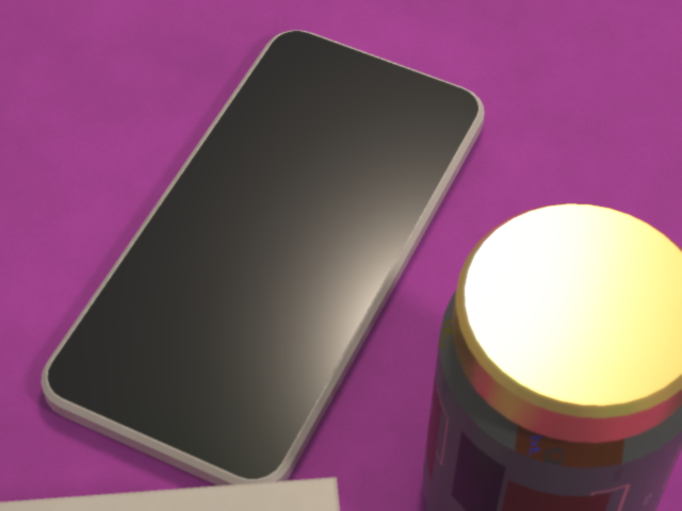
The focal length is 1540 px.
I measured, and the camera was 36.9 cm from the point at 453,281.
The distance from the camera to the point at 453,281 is 36.9 cm.
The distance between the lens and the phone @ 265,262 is 36.3 cm.
